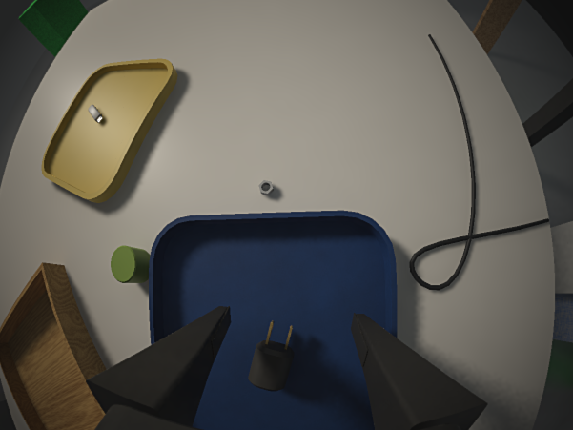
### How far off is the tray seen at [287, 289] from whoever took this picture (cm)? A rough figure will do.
Approximately 17 cm.

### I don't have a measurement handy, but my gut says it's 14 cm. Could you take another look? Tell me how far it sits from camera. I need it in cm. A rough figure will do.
Maybe 17 cm.

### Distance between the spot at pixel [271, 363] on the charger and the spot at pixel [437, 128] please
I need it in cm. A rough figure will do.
It comes to 23 cm.

